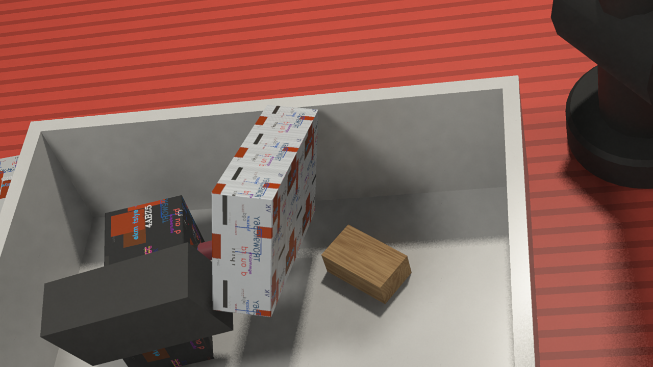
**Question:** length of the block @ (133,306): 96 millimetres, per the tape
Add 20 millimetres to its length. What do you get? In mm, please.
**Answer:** 116 millimetres.

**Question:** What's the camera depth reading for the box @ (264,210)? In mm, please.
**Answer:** About 540 millimetres.

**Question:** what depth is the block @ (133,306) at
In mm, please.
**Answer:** About 560 millimetres.

